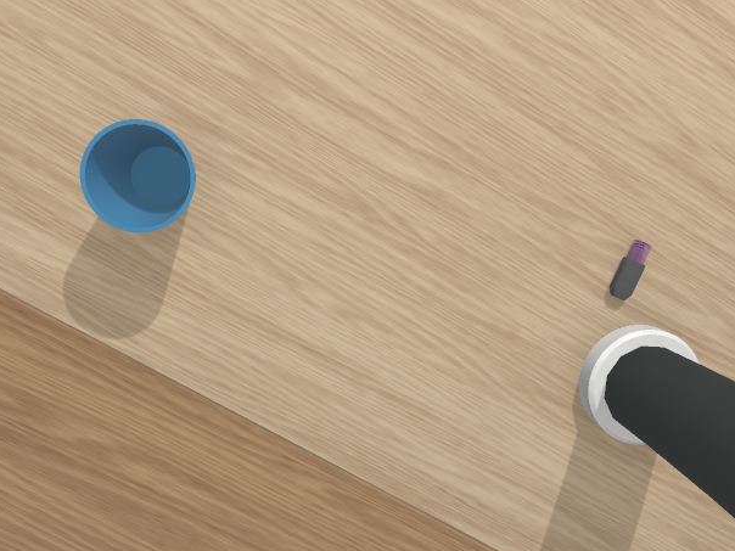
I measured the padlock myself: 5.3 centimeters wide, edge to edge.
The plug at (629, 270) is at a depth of 53 centimeters.
